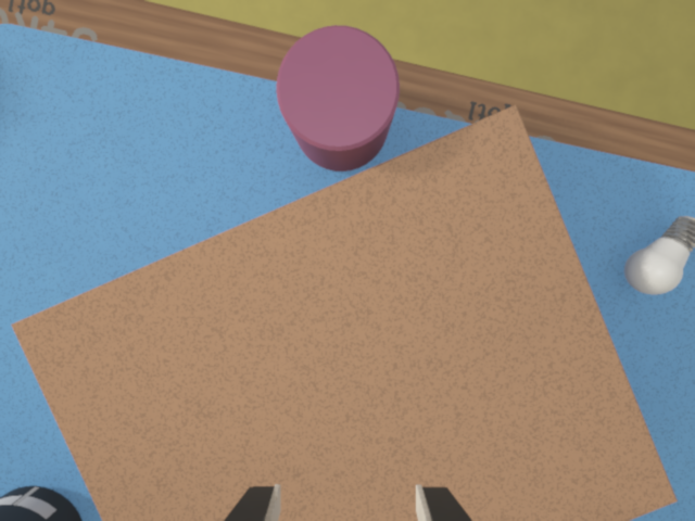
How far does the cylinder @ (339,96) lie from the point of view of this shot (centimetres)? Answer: Maybe 15.6 cm.
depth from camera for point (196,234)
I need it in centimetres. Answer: I'd estimate 20.9 cm.
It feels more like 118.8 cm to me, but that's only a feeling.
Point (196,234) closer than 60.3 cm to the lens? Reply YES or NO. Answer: YES
